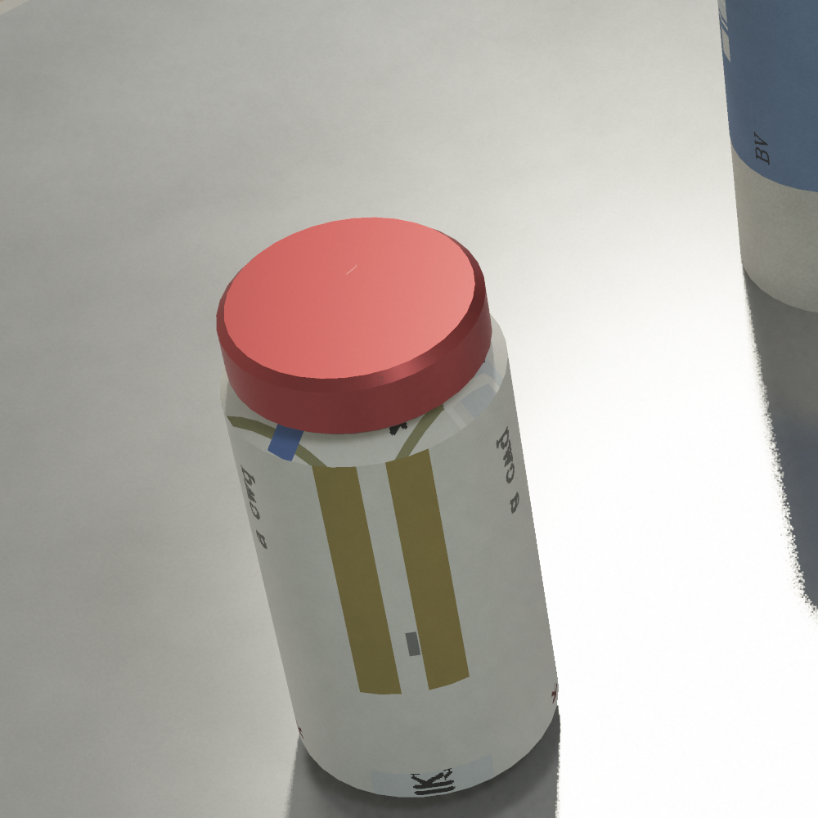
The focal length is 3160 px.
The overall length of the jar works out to 13.3 centimeters.
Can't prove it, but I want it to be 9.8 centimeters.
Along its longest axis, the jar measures 13.3 centimeters.
